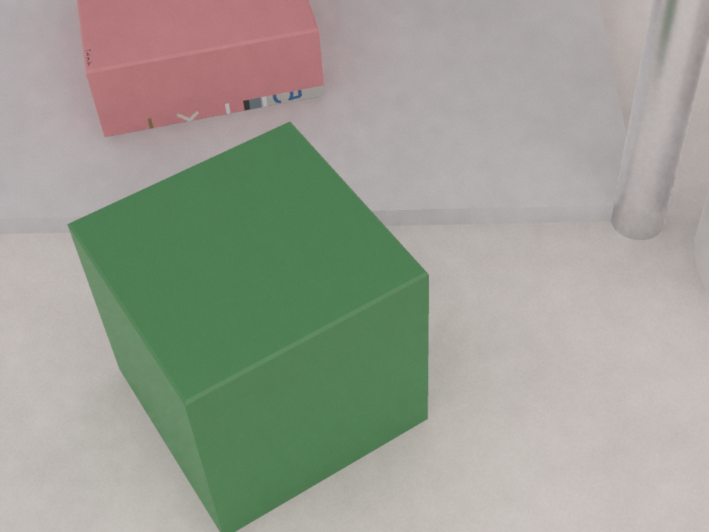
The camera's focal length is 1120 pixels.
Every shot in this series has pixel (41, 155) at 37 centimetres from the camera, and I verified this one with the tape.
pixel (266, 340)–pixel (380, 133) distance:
14 centimetres
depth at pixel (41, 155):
37 centimetres
